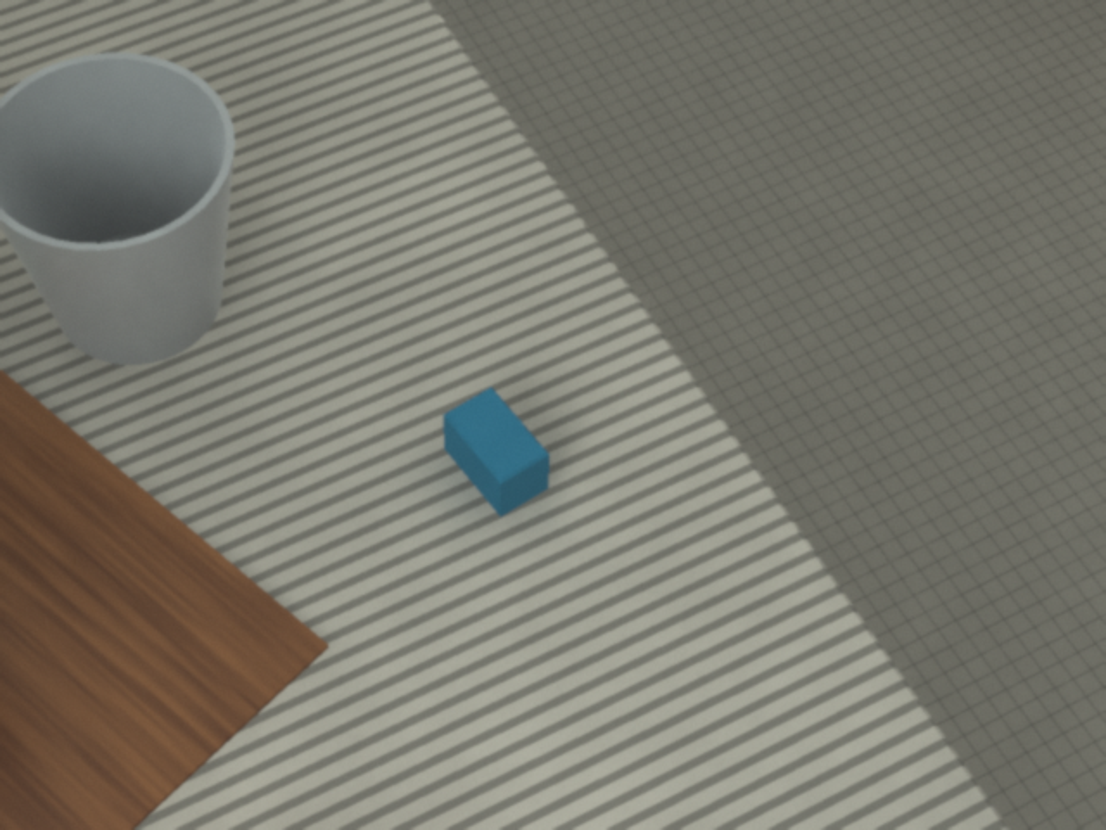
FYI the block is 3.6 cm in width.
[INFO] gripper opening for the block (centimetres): 3.6
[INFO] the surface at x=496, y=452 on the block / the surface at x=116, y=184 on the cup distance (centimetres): 24
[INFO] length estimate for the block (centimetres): 5.4
